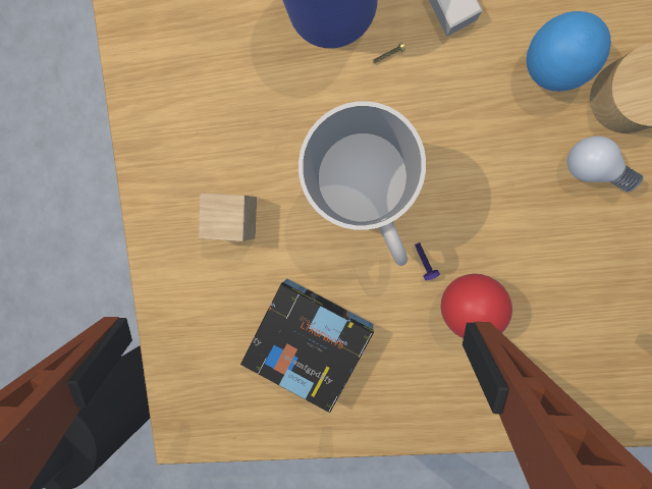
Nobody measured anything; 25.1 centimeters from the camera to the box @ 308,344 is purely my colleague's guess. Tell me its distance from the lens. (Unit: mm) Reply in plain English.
In camera coordinates, the box @ 308,344 has a depth of 351 mm.
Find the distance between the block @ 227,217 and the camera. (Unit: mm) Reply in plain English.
The camera sees the block @ 227,217 at a depth of 339 mm.
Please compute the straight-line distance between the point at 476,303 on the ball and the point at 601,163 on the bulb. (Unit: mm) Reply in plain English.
A string stretched from the point at 476,303 on the ball to the point at 601,163 on the bulb would measure 146 mm.
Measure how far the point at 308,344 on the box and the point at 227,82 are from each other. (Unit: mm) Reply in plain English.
As the crow flies, the point at 308,344 on the box to the point at 227,82 is 251 mm.
